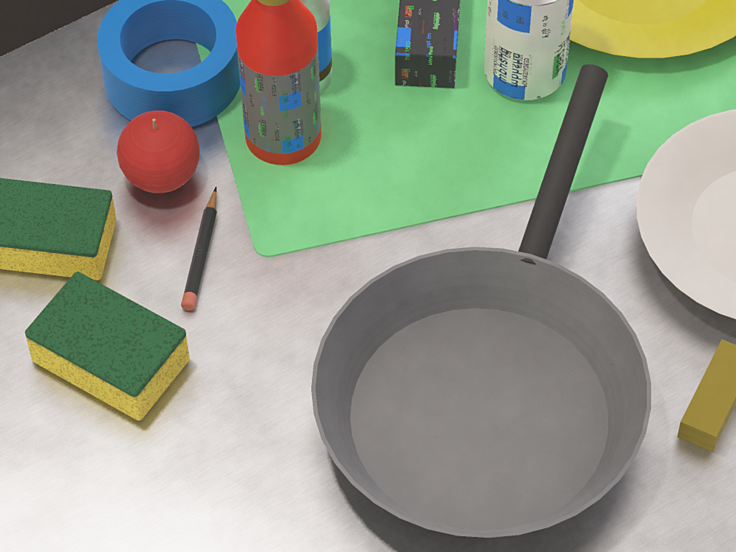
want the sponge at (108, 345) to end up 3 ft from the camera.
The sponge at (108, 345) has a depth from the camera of 5 ft.
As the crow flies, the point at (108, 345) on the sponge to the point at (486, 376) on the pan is 1 ft.
